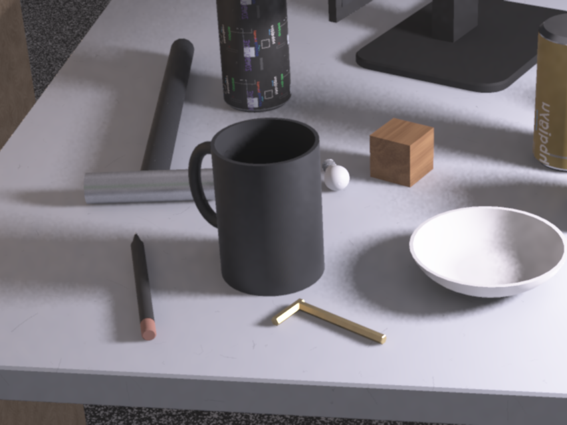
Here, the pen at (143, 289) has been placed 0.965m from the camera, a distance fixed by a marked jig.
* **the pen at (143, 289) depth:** 0.965m
